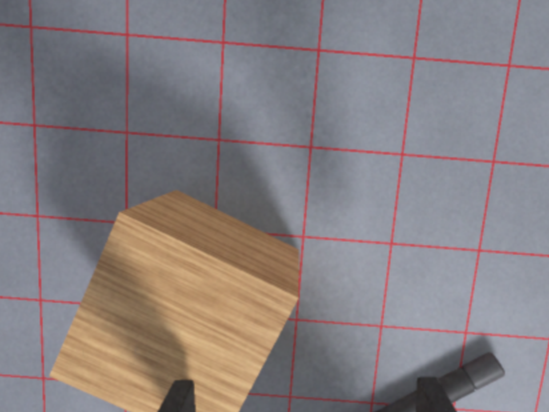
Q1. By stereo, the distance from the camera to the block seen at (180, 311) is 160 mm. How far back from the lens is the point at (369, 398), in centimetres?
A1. 23.8

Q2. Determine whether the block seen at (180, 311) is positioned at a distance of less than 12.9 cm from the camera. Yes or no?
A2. no

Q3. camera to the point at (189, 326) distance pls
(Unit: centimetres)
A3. 16.1

